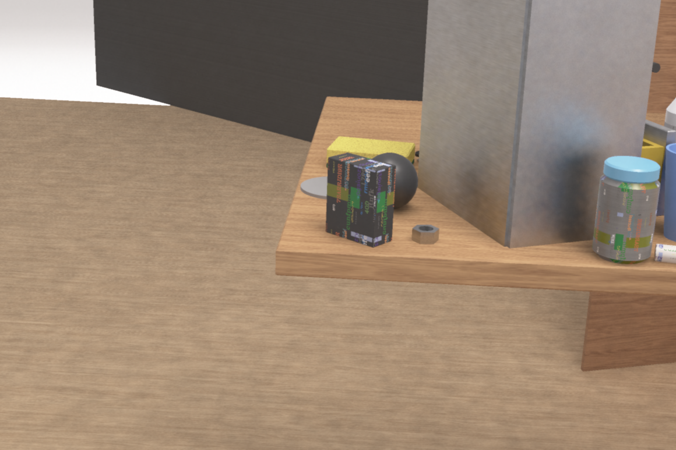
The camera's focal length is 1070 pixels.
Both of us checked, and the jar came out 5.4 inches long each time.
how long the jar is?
The answer is 5.4 inches.
